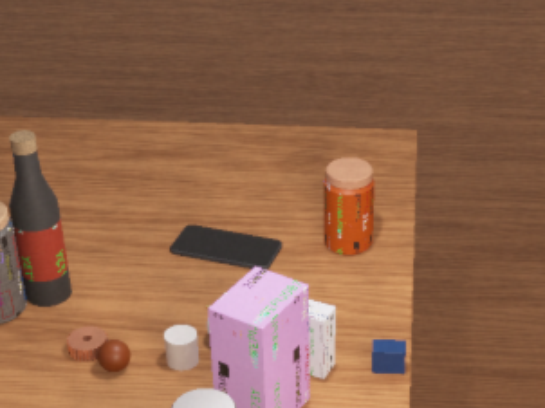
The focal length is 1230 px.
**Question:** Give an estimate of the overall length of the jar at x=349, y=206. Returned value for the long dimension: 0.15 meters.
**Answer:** 0.15 meters

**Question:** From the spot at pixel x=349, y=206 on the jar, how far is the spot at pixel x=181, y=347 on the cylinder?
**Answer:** 0.37 meters

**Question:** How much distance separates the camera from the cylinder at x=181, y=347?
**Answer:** 1.72 meters

